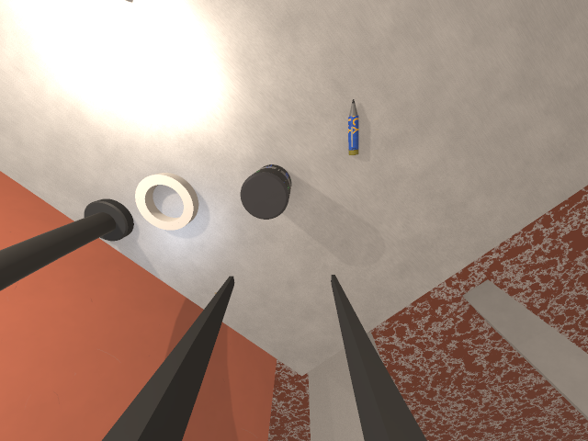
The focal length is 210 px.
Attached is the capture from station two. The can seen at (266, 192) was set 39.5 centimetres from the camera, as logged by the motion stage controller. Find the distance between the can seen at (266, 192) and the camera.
The distance from the camera to the can seen at (266, 192) is 39.5 centimetres.
